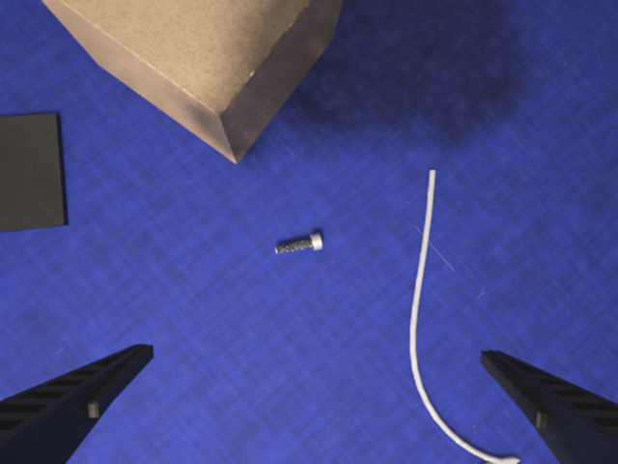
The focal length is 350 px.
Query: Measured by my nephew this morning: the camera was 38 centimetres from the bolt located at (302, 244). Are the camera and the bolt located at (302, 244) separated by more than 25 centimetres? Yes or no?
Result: yes
